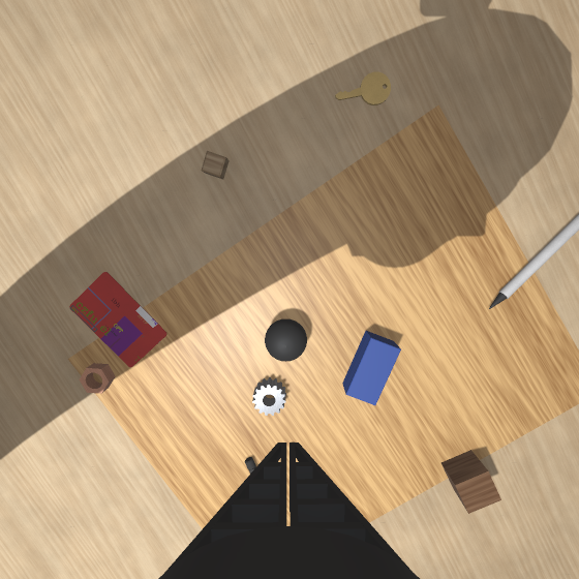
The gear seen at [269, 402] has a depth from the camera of 35.9 cm.
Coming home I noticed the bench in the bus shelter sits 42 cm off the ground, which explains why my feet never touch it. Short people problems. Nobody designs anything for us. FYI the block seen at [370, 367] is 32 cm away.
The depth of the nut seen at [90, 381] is 34.7 cm.
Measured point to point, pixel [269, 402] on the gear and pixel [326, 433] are 6.8 cm apart.
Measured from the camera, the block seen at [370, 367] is 32 cm away.
